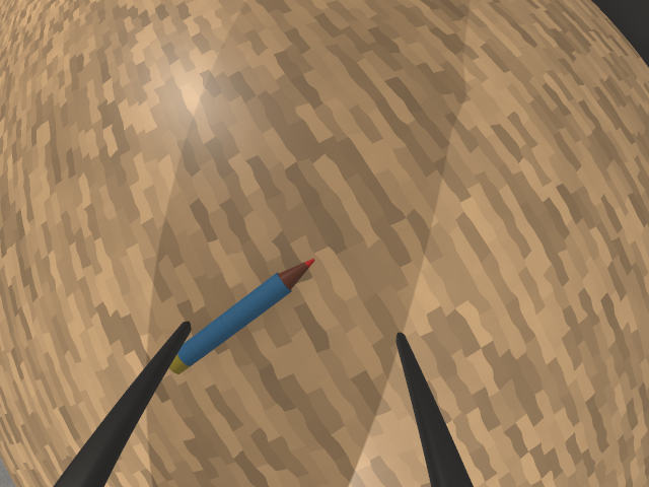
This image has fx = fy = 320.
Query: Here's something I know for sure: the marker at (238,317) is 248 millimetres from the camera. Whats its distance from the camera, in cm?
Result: It's 24.8 cm away.
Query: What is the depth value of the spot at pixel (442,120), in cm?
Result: 28.6 cm.
